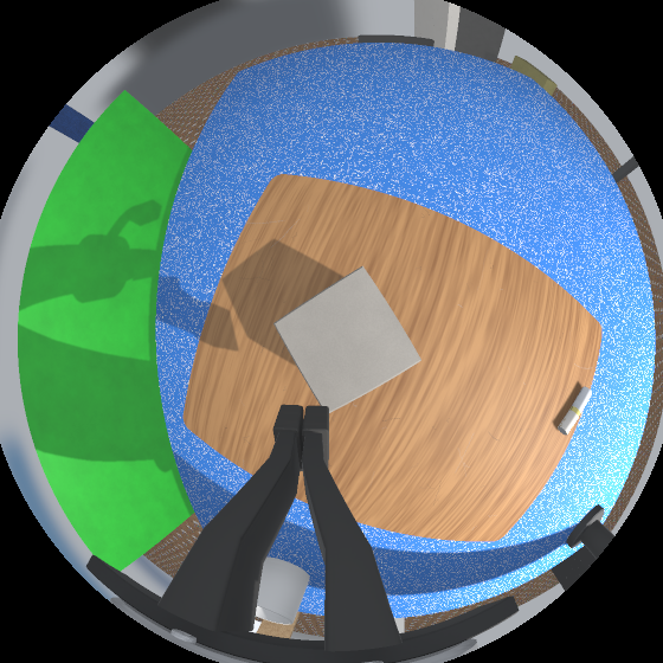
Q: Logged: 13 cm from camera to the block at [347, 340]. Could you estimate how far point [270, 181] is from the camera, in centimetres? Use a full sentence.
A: The distance from the camera to point [270, 181] is 22.1 cm.
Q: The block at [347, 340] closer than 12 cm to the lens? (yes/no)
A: No.
